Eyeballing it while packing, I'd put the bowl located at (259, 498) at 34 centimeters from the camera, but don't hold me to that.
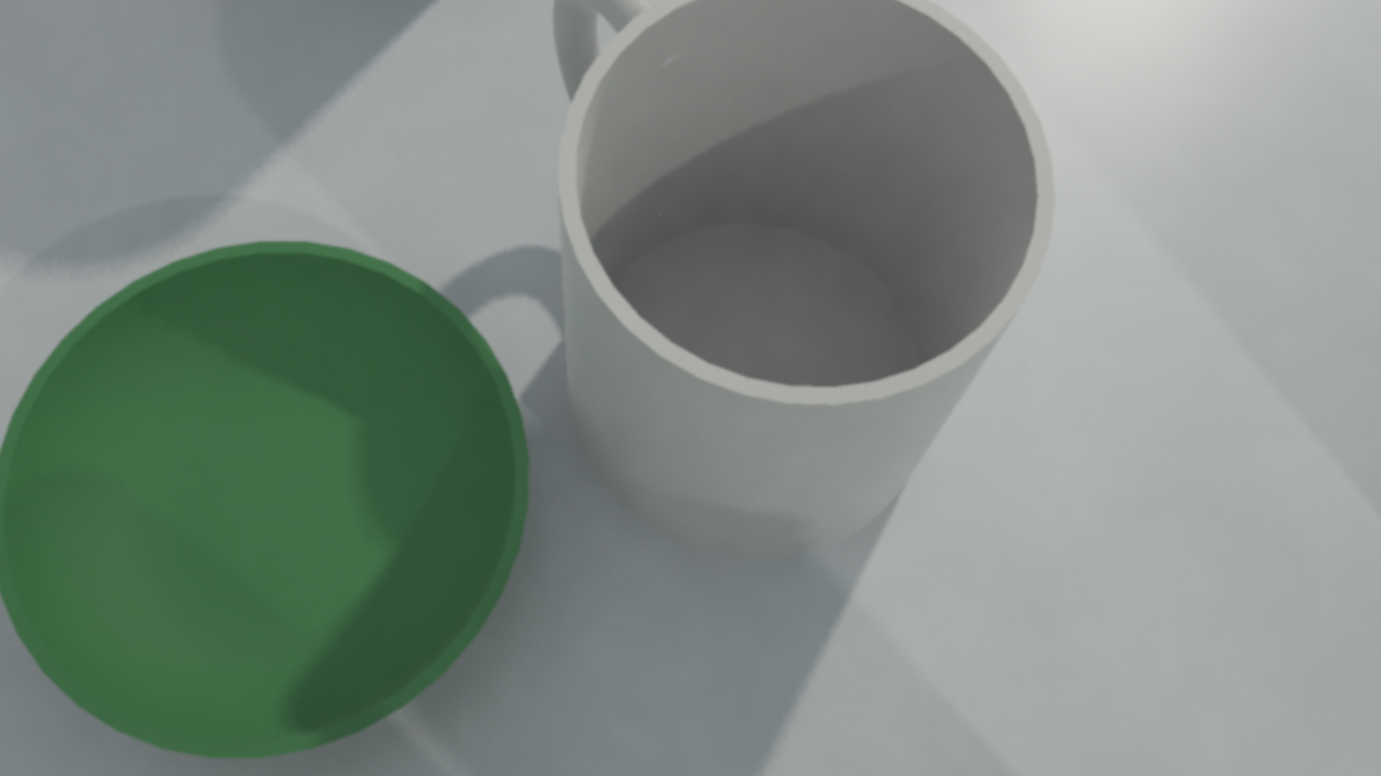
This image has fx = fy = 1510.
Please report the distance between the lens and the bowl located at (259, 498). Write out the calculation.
Actual size ≈ 11.3 cm
Edges: (65, 693), (453, 305)
Size in the image = √((453 - 65)² + (693 - 305)²) = 549 px
Depth = focal length · actual size / size in the image = 1510 · 11.3 / 549 = 31.1 cm
